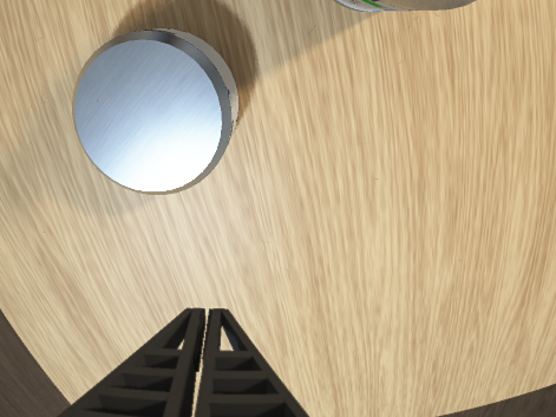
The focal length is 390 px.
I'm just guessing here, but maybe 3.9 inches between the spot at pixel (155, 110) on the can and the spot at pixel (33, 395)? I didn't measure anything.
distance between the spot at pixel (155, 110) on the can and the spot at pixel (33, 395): 76.2 inches
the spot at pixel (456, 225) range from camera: 9.3 inches
